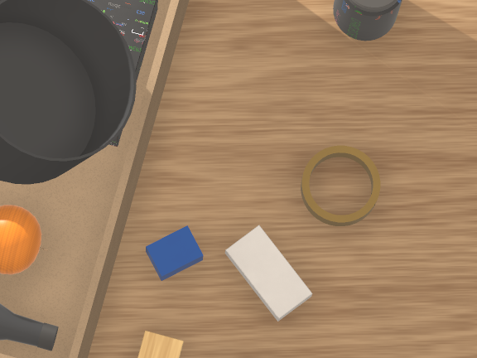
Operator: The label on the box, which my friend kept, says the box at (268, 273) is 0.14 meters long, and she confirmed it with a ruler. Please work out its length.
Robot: 0.14 meters.
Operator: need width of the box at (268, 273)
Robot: 0.07 meters.
